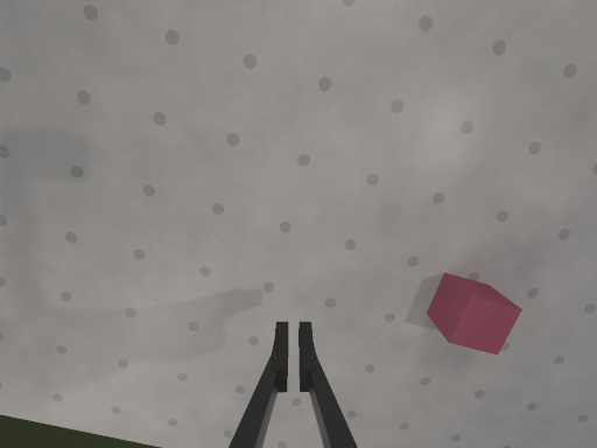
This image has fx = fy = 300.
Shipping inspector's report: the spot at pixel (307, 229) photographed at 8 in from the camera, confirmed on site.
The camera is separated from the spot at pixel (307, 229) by 8 in.
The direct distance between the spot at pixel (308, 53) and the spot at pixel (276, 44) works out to 0.7 in.
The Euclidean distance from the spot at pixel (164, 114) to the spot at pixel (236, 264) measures 4.2 in.
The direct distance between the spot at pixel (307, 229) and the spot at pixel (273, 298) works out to 2.3 in.
